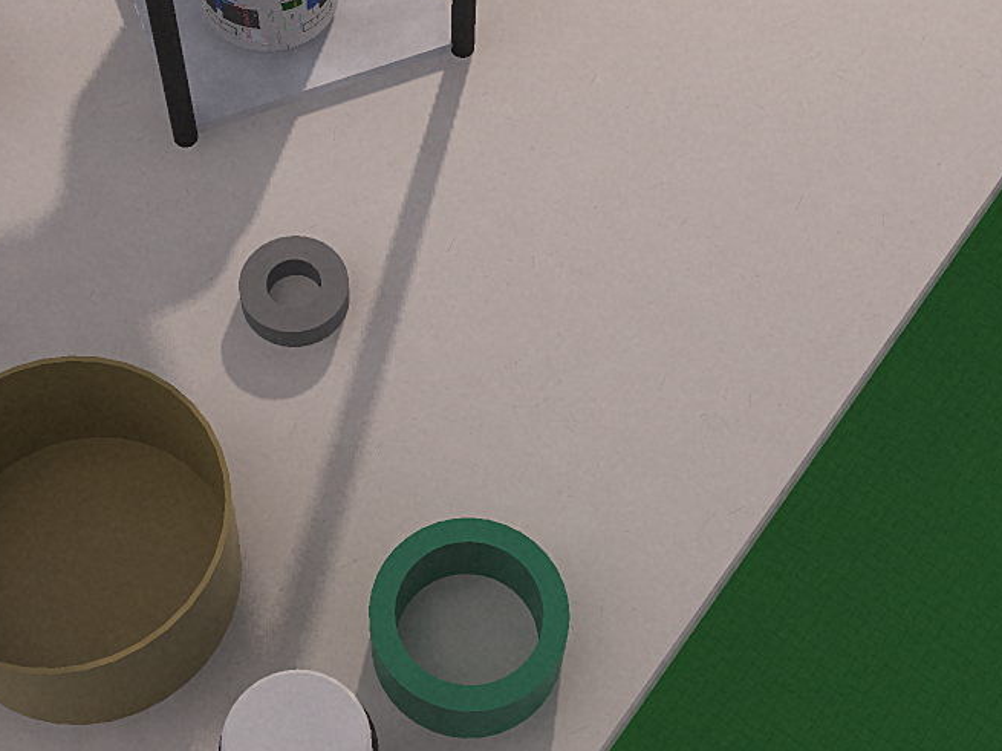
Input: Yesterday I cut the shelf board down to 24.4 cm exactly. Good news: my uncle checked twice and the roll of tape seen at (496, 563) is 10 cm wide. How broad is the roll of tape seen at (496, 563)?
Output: 10 cm
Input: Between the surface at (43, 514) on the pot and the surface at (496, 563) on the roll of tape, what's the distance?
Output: 25.1 cm
